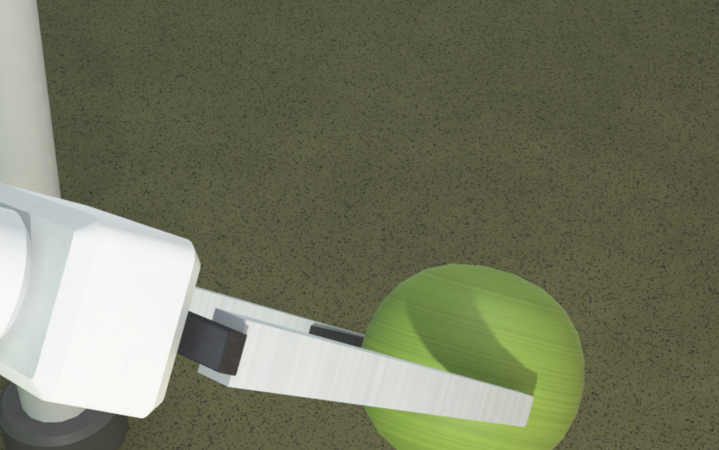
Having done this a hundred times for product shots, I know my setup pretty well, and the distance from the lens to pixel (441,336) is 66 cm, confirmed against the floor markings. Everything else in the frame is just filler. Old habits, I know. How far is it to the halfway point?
That comes to 33 cm.
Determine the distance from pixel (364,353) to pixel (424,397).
A string stretched from pixel (364,353) to pixel (424,397) would measure 3.6 cm.
